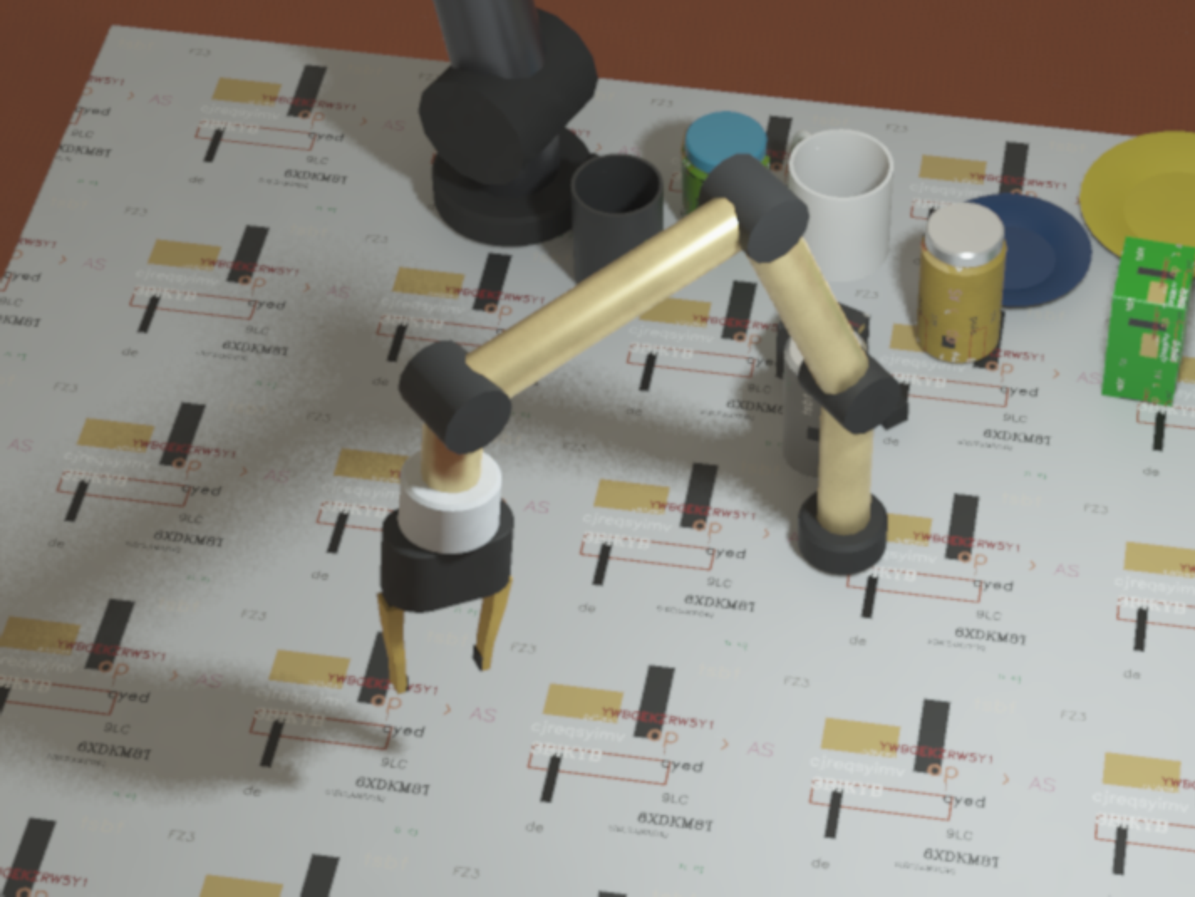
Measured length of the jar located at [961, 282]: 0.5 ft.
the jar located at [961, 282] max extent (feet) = 0.5
